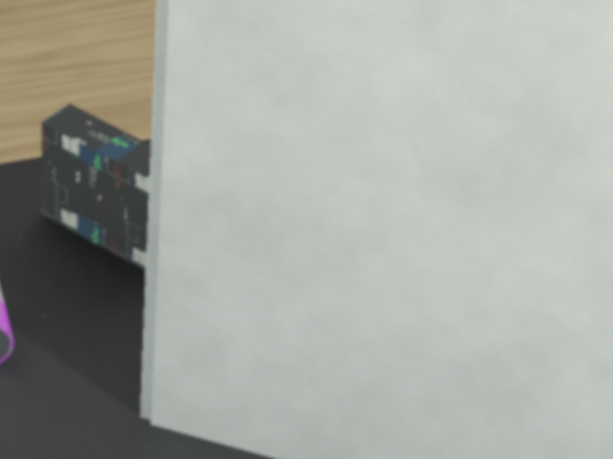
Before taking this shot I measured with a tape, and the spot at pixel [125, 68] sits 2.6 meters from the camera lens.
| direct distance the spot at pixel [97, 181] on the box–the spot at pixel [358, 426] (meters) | 0.19 |
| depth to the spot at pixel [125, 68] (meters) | 2.6 |
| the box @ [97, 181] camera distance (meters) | 1.3 |
